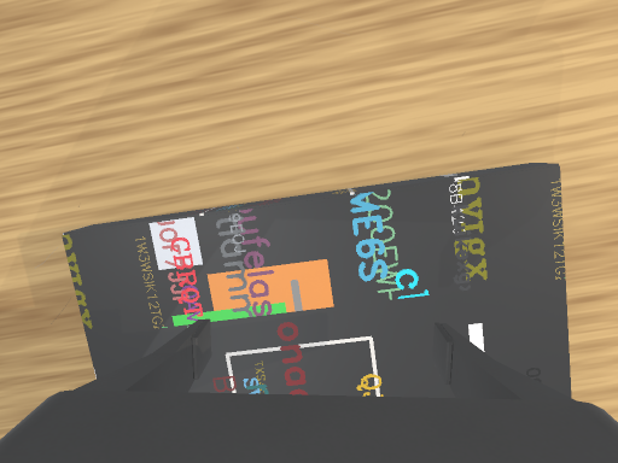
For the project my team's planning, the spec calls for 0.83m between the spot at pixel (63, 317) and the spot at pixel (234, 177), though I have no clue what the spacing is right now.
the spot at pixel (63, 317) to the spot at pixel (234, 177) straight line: 0.12m.
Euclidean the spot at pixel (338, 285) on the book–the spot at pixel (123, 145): 0.126m.
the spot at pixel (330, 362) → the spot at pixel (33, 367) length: 0.165m.
